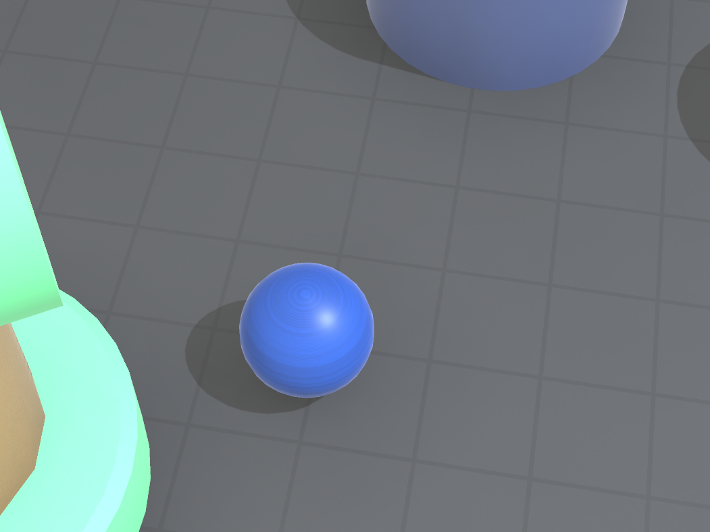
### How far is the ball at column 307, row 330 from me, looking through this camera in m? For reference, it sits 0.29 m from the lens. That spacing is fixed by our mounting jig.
The camera is 0.29 m from the ball at column 307, row 330.

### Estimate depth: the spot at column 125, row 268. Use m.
The depth is 0.33 m.

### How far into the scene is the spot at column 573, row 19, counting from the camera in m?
0.35 m.

